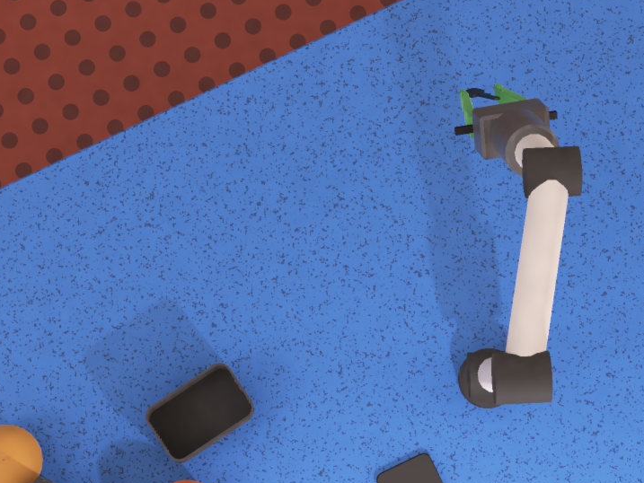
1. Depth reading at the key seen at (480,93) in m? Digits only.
3.05
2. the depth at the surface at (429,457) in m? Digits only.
3.11
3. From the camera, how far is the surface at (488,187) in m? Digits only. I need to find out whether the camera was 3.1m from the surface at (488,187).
3.16
